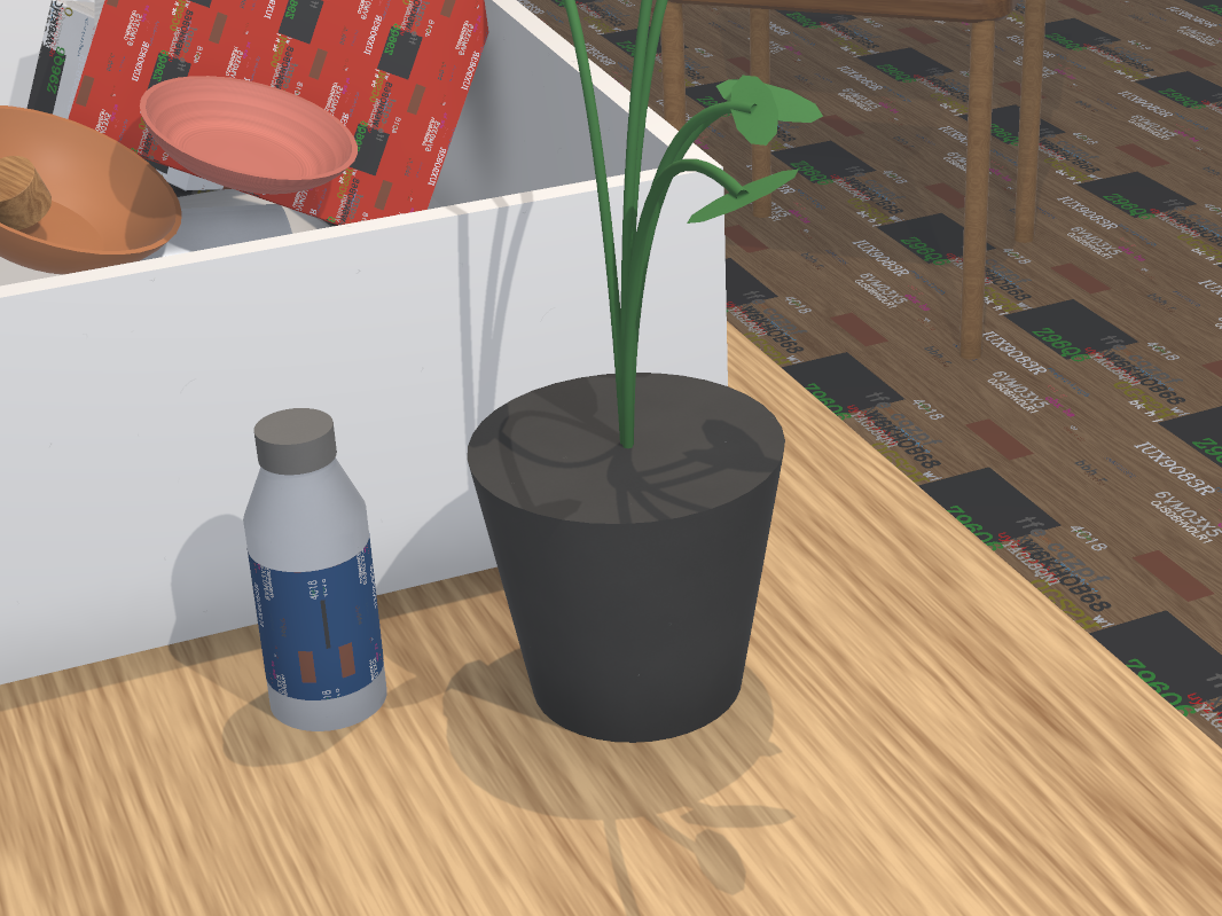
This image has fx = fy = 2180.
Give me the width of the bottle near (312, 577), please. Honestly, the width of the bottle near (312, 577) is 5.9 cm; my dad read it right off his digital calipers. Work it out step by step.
True span ~ 5.9 cm (from the question)
So the width is 5.9 cm.
